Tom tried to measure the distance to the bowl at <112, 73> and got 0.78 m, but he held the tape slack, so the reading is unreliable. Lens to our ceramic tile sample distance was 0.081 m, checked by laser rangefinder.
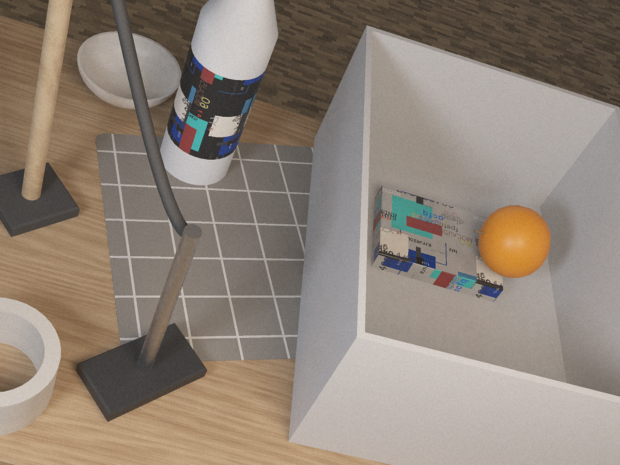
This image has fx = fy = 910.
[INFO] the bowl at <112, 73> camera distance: 1.032 m.
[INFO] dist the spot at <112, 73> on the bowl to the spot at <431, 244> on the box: 0.405 m.
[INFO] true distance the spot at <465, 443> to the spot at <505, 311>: 0.237 m.
